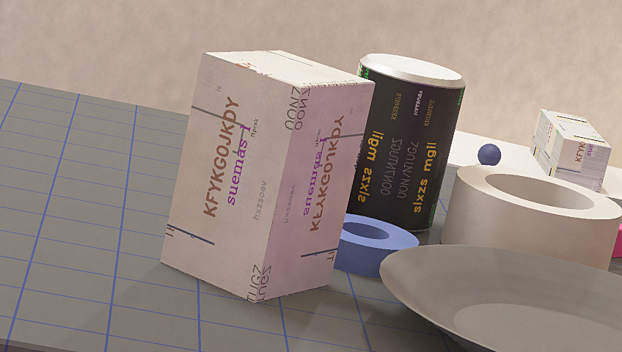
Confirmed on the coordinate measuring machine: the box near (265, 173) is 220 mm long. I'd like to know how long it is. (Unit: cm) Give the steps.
Actual size = 22.0 cm (from the question)
So the length is 22.0 cm.
